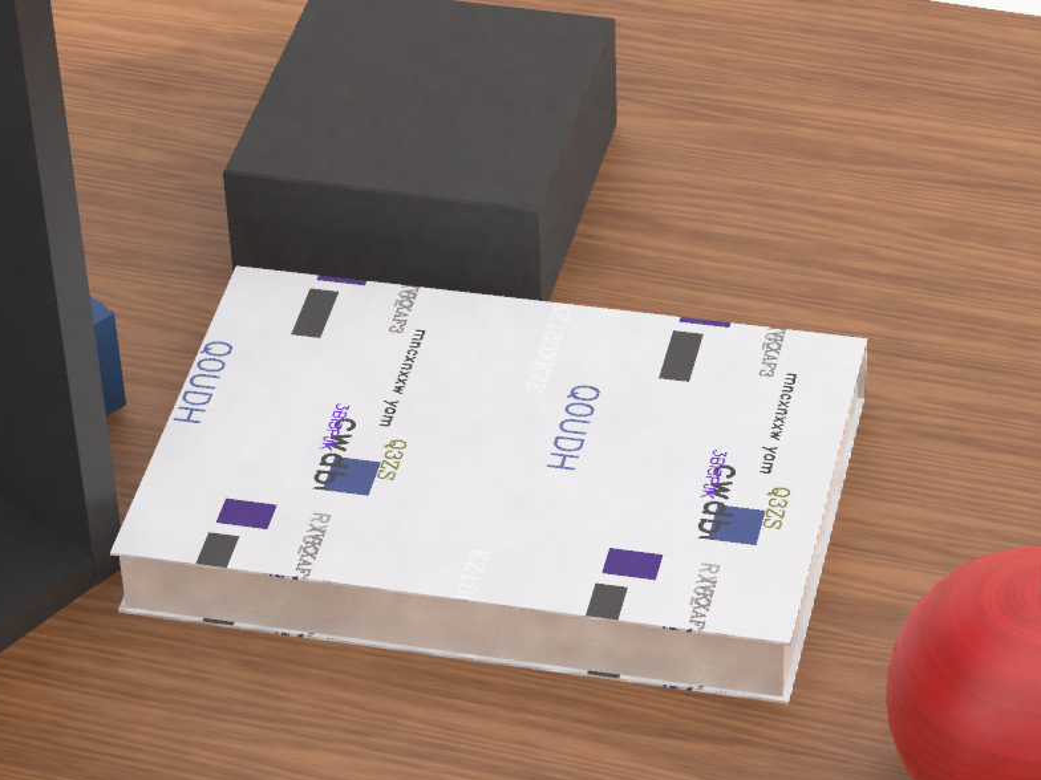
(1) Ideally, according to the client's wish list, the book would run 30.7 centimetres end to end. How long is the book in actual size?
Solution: 19.9 centimetres
